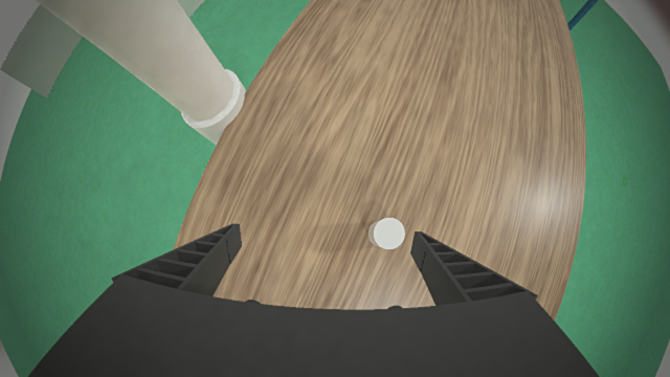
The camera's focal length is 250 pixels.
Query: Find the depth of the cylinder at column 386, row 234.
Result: 0.215 m.
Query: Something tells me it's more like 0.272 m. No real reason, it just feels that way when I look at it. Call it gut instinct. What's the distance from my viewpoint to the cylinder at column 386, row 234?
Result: 0.215 m.
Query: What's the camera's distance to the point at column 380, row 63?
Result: 0.301 m.
